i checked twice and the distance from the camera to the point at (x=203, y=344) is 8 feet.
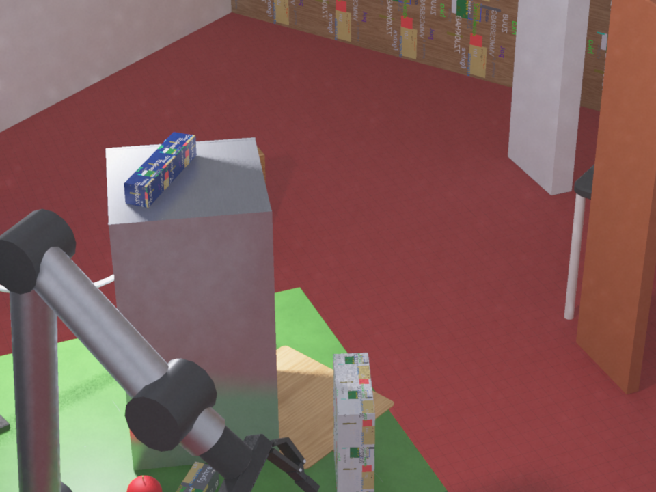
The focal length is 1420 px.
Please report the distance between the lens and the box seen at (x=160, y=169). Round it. ~8 feet
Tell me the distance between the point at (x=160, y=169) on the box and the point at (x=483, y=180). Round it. ~10 feet
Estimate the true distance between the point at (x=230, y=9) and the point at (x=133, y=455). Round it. ~14 feet
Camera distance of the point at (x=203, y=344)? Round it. 8 feet
